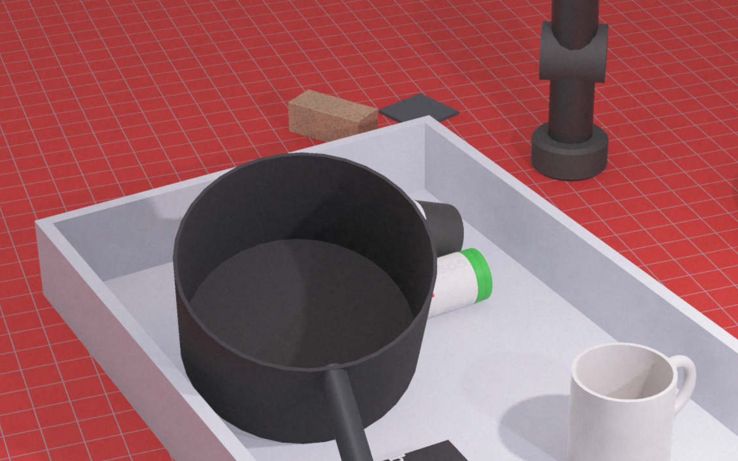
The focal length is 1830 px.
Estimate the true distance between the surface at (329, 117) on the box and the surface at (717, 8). About 0.56 meters.
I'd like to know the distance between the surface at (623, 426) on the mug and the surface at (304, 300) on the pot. Approximately 0.3 meters.
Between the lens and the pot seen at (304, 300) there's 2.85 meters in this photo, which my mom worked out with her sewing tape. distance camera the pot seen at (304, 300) 2.85 meters, as you mentioned.
